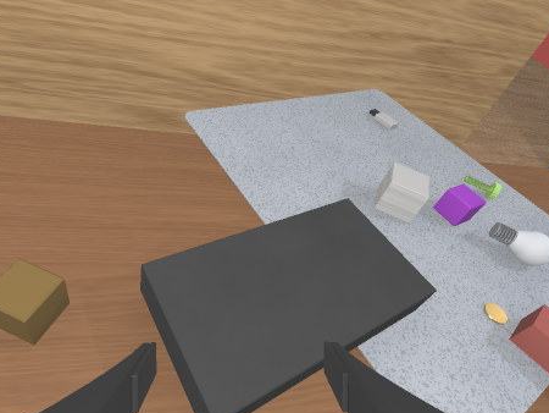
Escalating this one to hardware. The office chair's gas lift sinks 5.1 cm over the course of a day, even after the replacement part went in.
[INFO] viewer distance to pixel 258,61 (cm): 71.5
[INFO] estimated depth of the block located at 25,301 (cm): 18.6
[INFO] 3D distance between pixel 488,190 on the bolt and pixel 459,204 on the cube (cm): 8.9
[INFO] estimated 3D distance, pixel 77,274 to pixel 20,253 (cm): 4.2
